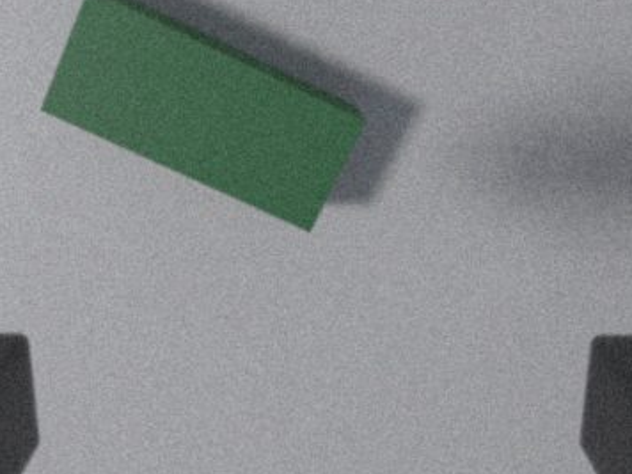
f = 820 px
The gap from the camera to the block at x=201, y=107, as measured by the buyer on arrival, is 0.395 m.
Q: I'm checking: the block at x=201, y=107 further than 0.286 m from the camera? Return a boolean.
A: true
